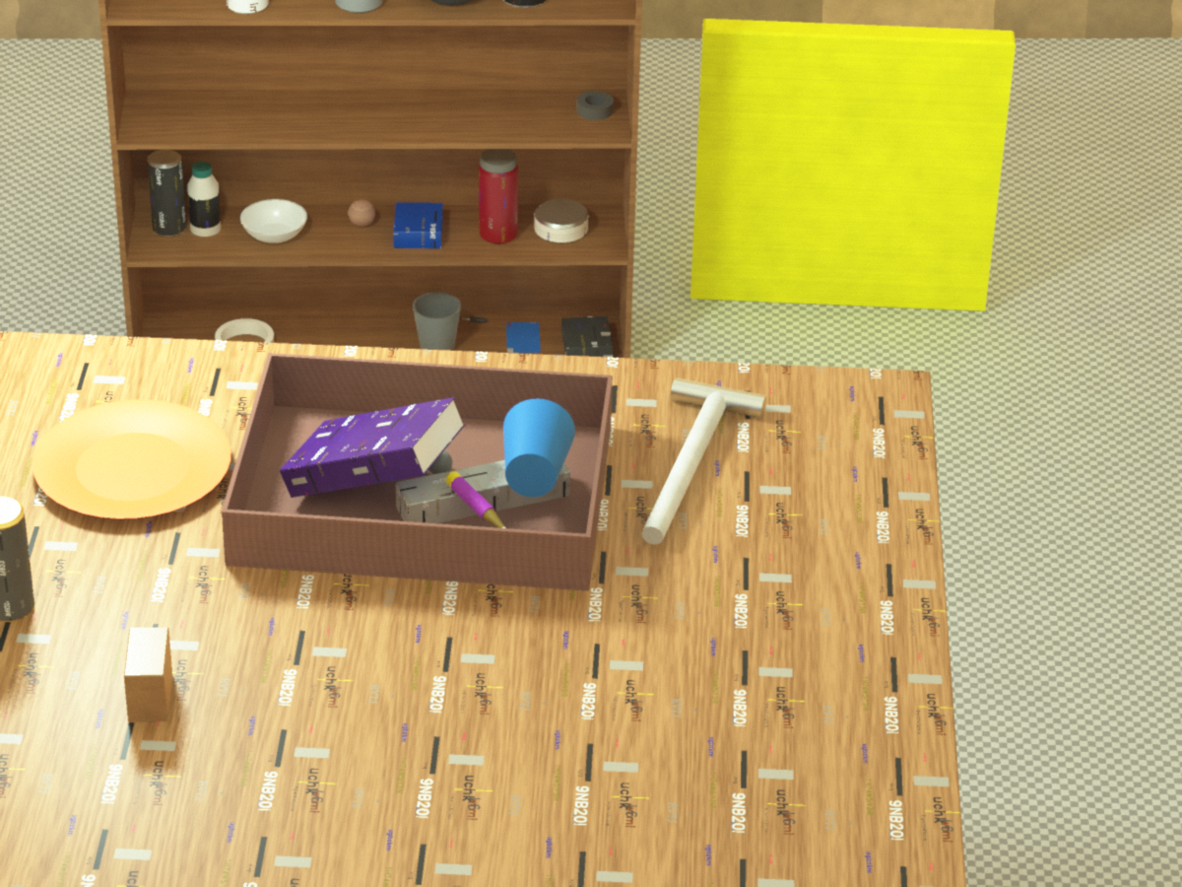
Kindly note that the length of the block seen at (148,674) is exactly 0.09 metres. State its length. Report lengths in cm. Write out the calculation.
Real size = 9.0 cm, as given
Answer: 9.0 cm
